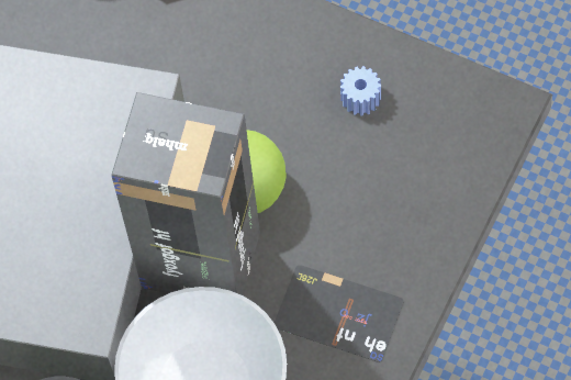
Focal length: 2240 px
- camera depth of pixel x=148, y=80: 5.6 feet
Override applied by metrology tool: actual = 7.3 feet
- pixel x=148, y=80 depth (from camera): 7.3 feet
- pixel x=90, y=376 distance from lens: 7.1 feet
